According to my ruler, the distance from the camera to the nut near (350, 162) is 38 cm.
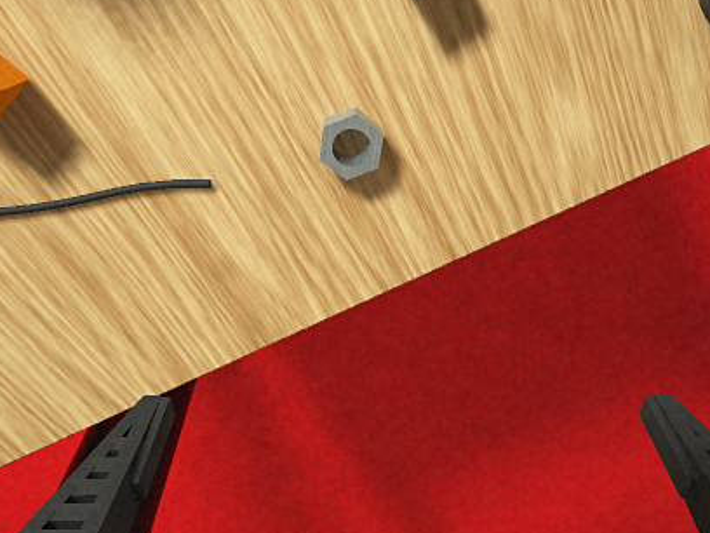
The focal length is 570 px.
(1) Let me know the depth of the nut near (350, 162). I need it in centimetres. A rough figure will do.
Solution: 38 cm, going by the figure you gave.
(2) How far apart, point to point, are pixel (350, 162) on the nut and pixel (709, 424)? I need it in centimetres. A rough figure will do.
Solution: I get 215 cm.
